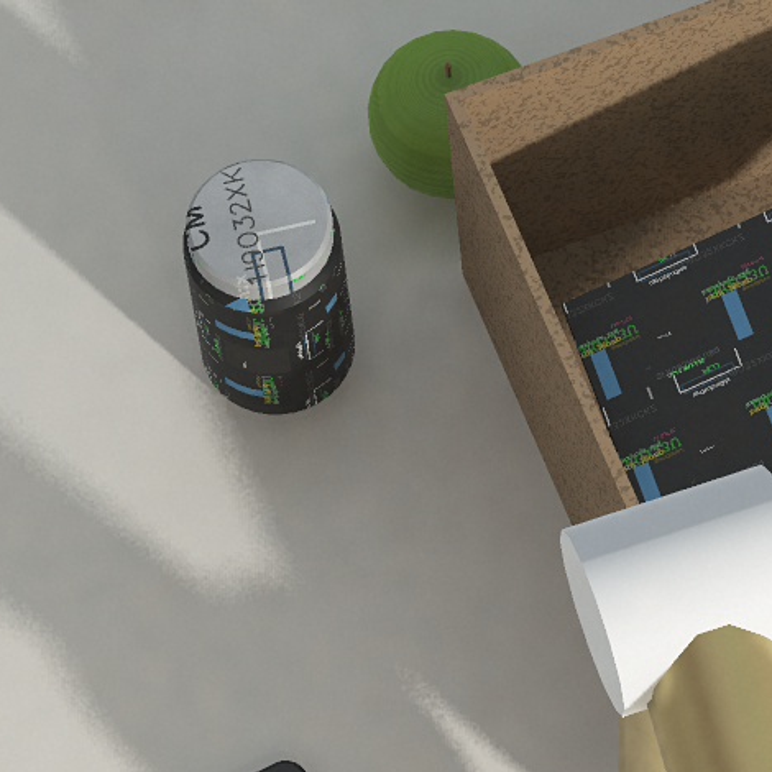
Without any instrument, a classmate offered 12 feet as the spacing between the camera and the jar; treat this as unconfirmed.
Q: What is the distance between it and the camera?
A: 9.5 feet
